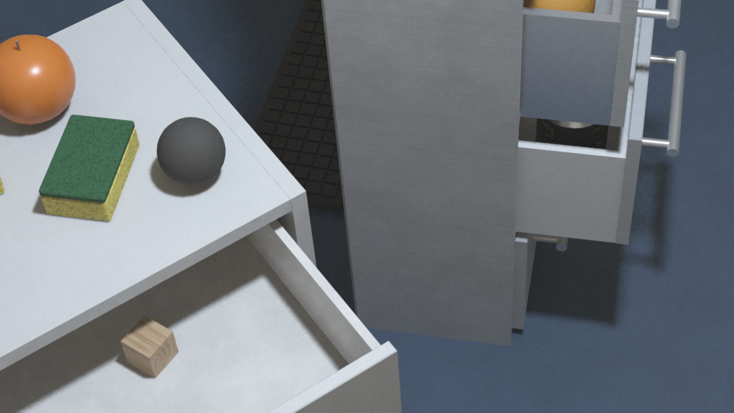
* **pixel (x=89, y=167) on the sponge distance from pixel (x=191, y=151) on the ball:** 9 centimetres
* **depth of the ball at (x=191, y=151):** 119 centimetres
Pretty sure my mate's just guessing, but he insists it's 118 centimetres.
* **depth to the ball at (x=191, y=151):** 119 centimetres
